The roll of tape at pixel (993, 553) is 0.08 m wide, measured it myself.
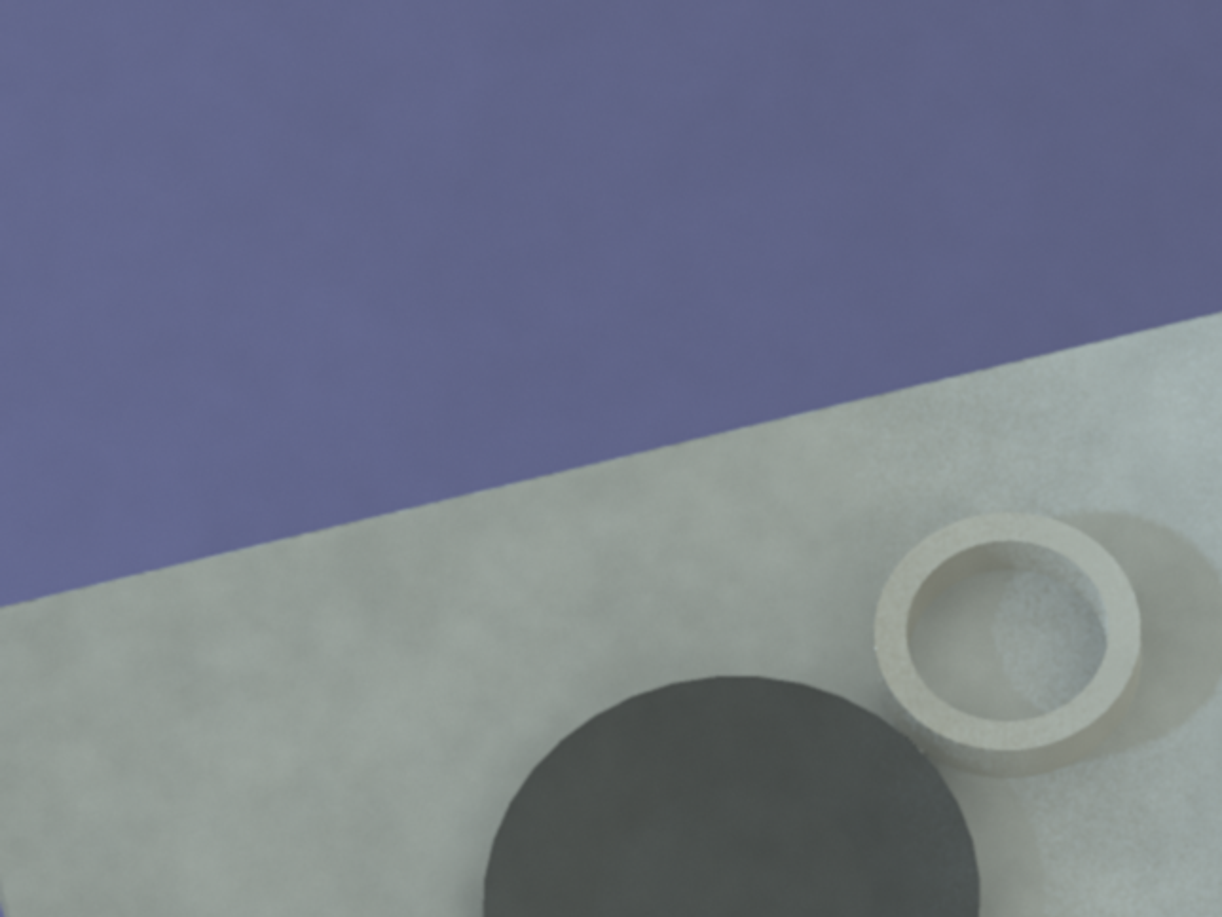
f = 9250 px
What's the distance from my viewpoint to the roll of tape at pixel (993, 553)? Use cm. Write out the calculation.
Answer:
Physical size ~ 8.0 cm (as stated)
Endpoints: (875, 645), (1139, 645)
Size in the image = 1139 - 875 = 264 px
Depth = focal length * physical size / size in the image = 9250 * 8.0 / 264 = 280.3 cm
